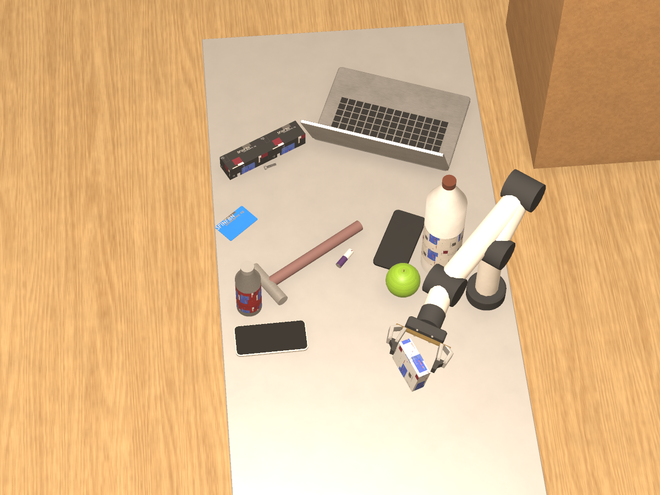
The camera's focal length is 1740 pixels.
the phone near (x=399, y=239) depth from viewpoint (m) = 3.95
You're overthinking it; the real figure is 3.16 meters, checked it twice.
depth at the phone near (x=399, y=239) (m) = 3.16
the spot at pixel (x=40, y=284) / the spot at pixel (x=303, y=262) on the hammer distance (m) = 0.97
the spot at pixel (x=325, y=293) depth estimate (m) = 3.1
